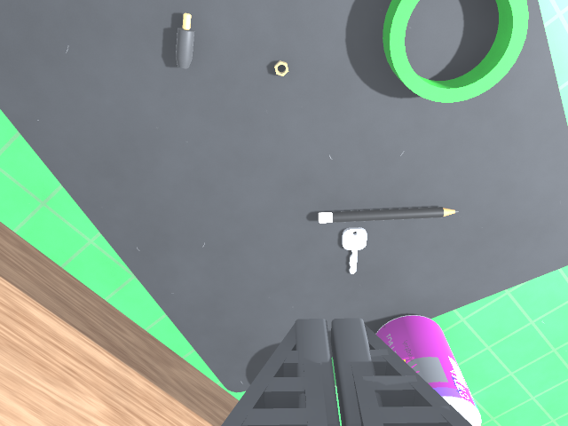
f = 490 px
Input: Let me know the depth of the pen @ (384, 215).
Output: 16.9 inches
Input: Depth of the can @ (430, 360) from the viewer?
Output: 17.2 inches
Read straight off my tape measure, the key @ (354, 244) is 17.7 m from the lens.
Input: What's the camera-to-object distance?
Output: It looks closer to 17.7 inches, so I'd double-check that 17.7 m.
